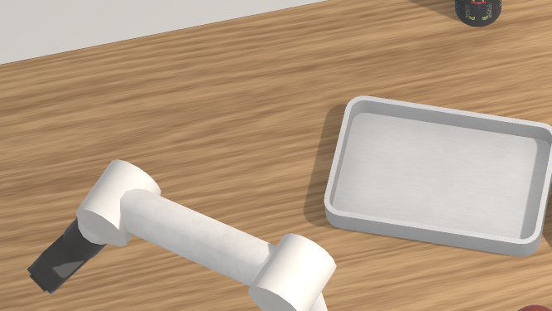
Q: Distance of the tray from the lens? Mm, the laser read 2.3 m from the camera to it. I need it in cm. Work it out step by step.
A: Distance ≈ 230.0 cm (given)
Answer: 230.0 cm
